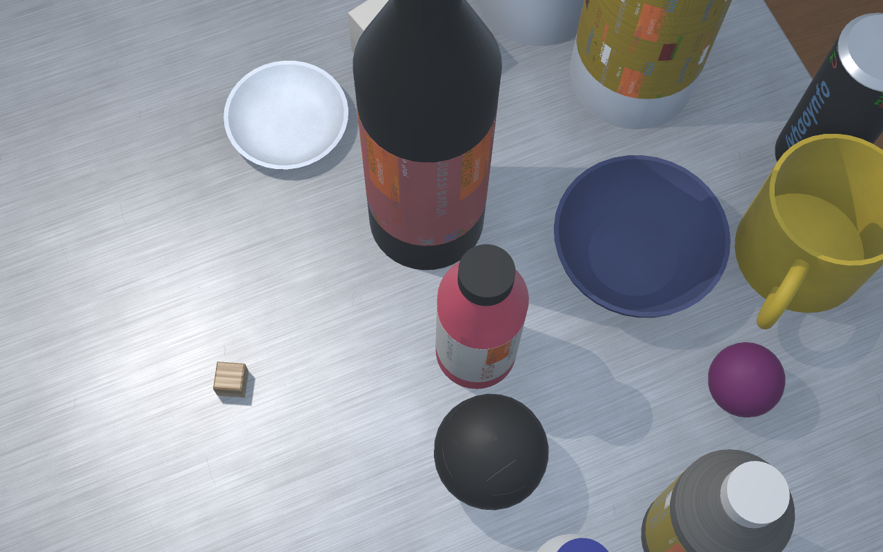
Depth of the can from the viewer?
65 centimetres
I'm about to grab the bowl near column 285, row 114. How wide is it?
8.3 centimetres
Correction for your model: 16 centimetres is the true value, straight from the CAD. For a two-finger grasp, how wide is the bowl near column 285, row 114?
16 centimetres
